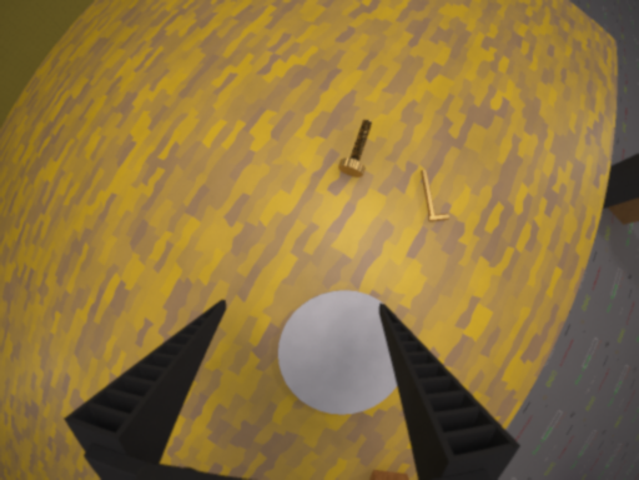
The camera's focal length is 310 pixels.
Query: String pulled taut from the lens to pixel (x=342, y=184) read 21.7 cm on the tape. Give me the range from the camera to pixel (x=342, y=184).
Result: 21.7 cm.
